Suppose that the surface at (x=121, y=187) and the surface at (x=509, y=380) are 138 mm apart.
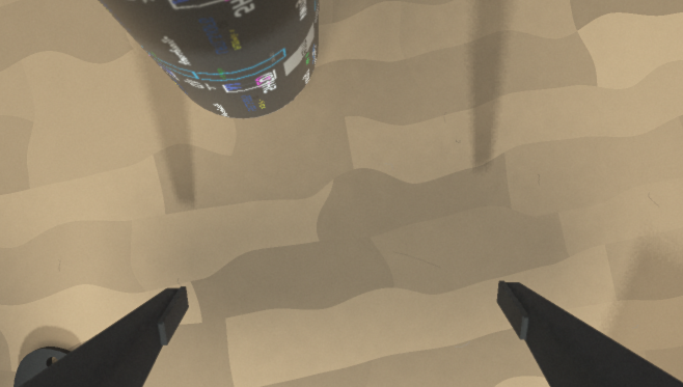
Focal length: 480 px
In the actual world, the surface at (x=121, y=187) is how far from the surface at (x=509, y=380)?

138 mm

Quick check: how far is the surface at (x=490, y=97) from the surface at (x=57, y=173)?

Approximately 141 mm

